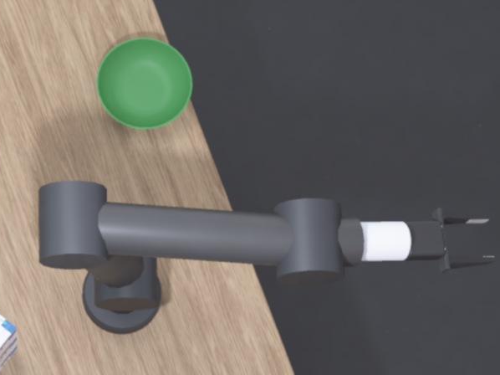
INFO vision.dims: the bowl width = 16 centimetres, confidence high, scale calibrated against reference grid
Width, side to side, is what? 16 centimetres
